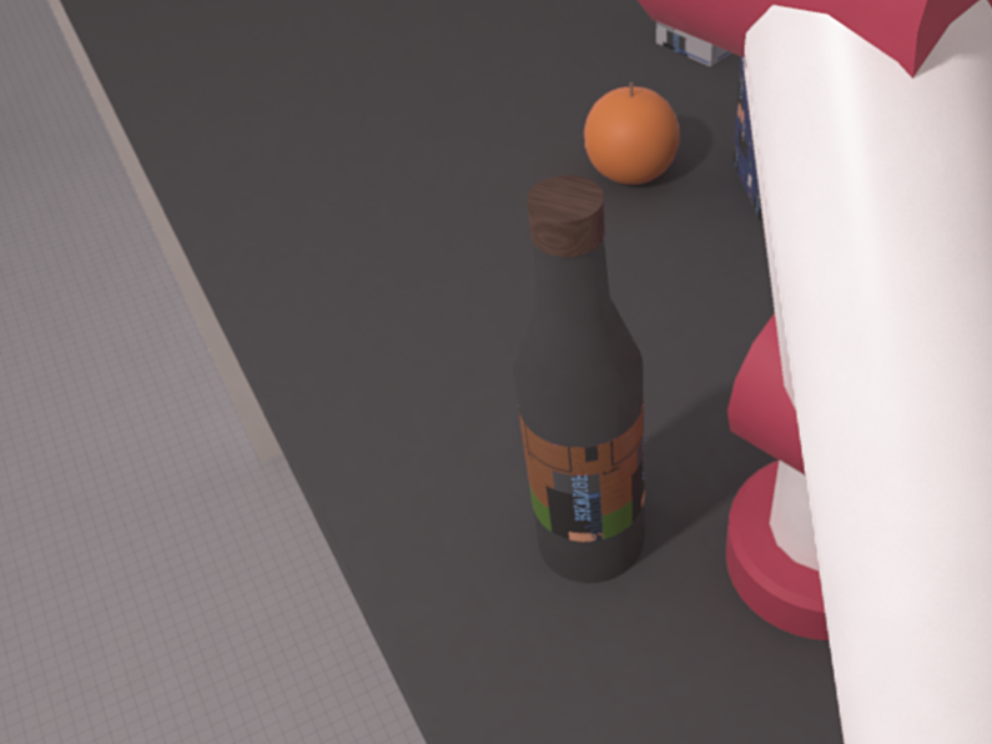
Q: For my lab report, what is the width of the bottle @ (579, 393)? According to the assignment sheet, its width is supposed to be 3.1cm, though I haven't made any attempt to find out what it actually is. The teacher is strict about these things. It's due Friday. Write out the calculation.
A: Depth ≈ 46.7 cm
Endpoints: (515, 388), (641, 370)
Size in pixels = √((641 − 515)² + (388 − 370)²) = 127 px
Focal length ≈ 1040 px
True size = depth × size in pixels / focal length = 46.7 × 127 / 1040 = 5.7 cm
